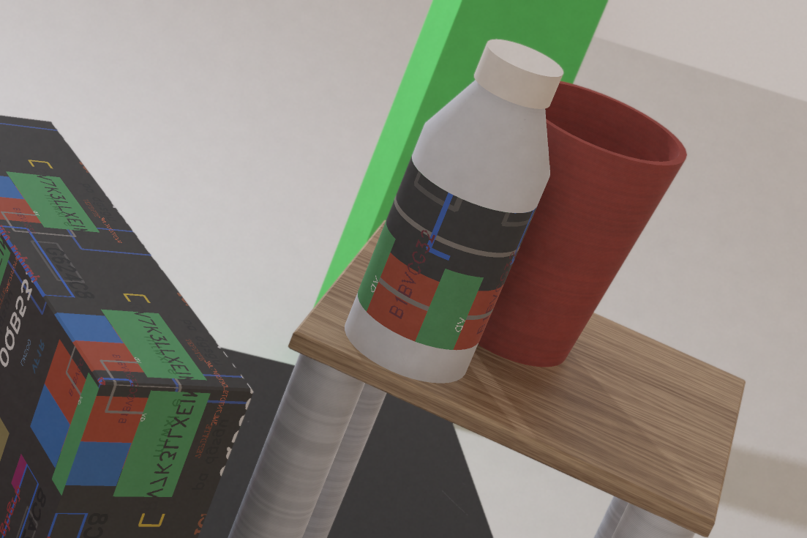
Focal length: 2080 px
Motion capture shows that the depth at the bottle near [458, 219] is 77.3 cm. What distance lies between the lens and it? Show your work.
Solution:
Depth = 77.3 cm (given)
No estimate is needed, so the answer is 77.3 cm.
